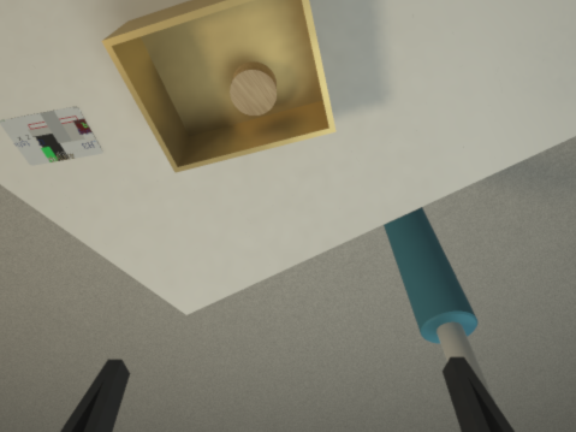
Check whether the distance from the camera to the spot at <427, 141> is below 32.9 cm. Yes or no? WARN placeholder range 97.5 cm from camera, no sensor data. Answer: no
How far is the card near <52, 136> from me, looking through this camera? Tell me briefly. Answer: Approximately 38.1 cm.
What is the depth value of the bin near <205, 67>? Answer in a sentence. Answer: The camera is 33.9 cm from the bin near <205, 67>.
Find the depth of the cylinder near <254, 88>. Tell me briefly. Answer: Roughly 33 cm.
